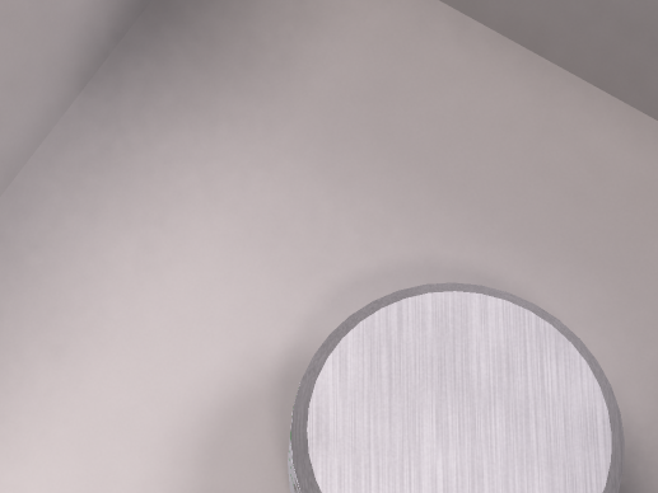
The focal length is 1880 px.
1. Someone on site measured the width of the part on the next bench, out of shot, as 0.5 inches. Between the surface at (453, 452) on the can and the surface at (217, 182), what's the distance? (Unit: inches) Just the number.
4.5
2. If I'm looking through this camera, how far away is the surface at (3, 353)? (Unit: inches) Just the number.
20.4
